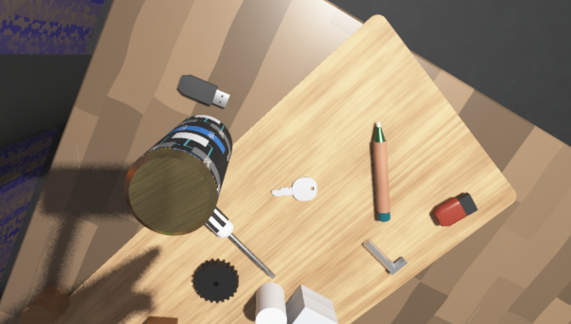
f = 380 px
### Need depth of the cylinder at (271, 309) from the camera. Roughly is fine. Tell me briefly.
0.34 m.

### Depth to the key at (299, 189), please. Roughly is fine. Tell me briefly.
The camera is 0.35 m from the key at (299, 189).

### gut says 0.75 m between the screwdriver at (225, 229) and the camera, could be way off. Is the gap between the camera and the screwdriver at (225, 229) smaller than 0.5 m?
Yes.

